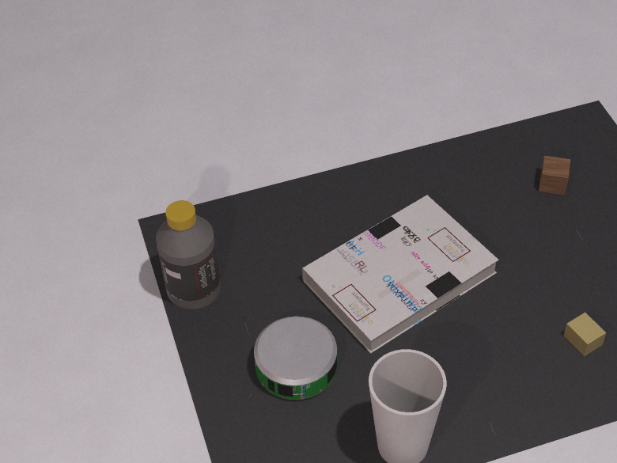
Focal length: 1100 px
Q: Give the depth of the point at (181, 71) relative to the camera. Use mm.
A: around 1452 mm
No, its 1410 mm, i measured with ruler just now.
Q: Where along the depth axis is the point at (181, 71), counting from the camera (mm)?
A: 1410 mm
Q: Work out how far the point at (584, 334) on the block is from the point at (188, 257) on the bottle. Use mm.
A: around 405 mm
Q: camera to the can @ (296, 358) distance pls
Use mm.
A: around 1078 mm
